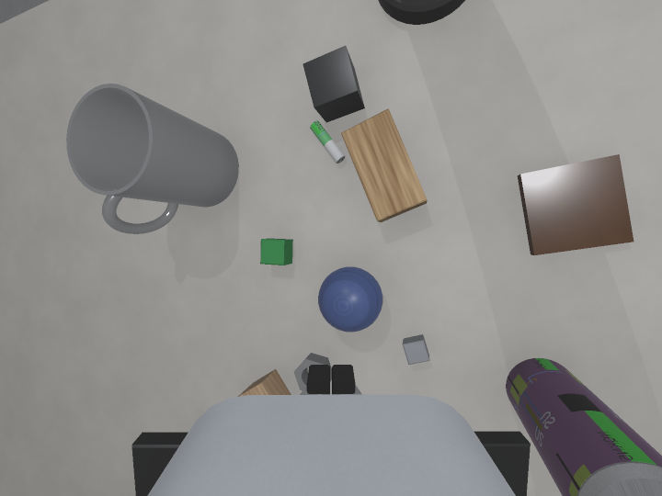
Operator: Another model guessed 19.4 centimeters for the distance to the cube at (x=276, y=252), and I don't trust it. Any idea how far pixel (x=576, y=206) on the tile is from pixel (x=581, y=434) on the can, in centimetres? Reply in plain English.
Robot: Around 16.5 centimeters.
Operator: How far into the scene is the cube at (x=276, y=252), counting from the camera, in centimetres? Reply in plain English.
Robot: That's 30.2 centimeters.
